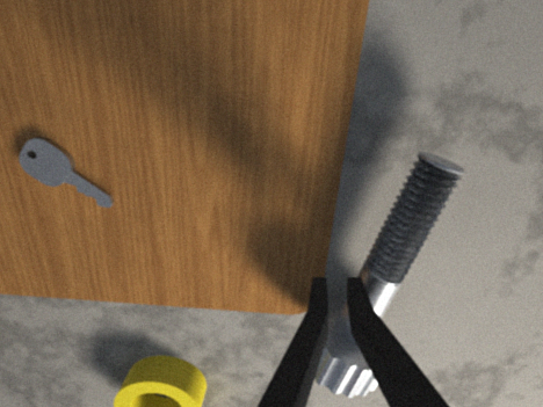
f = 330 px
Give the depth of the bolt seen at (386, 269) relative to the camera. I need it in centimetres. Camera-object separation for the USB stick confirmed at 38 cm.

14

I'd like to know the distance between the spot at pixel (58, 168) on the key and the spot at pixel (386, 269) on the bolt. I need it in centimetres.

15.6

